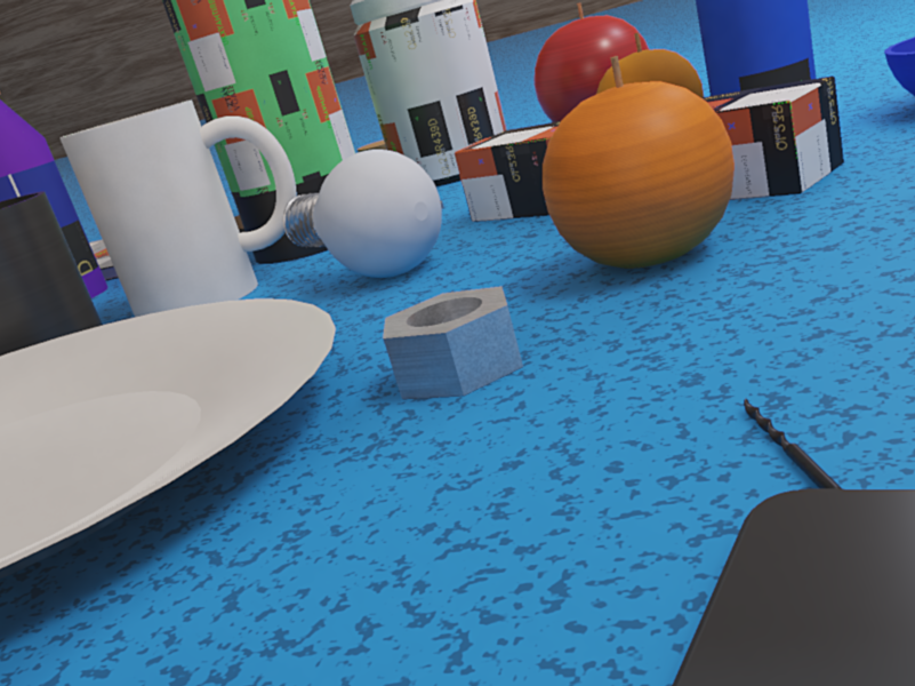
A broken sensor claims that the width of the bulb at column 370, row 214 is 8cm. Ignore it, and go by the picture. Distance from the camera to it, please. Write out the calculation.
True size: about 5.5 cm
Opposite edges: (322, 186), (435, 241)
Size in pixels = sqrt((435 - 322)^2 + (241 - 186)^2) = 126 px
Focal length: about 970 px
Depth = focal length * true size / size in pixels = 970 * 5.5 / 126 = 42.3 cm
